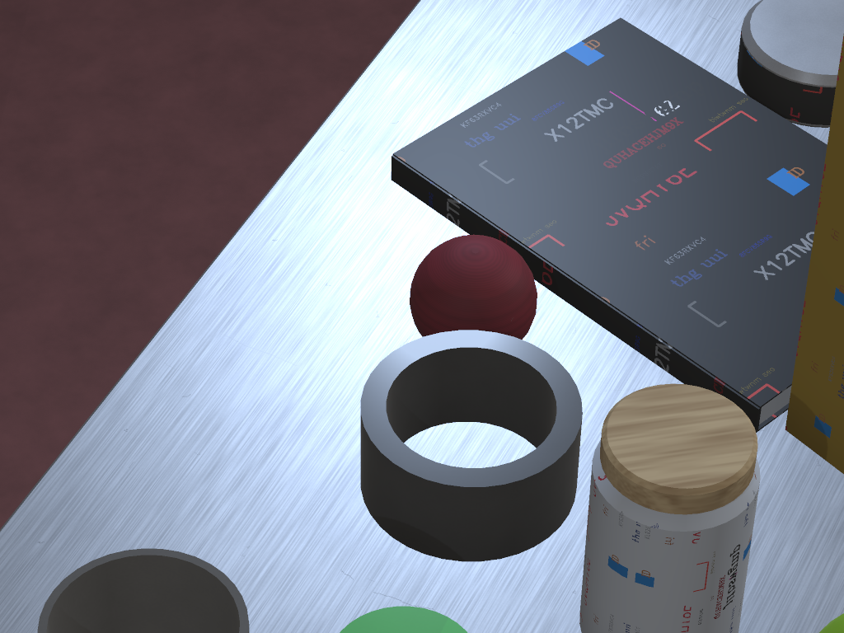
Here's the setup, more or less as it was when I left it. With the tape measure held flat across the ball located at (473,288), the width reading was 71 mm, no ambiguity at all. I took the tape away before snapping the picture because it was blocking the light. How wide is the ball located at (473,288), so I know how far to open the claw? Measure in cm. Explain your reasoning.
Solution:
True span = 7.1 cm (your figure)
No estimate is needed, so the answer is 7.1 cm.
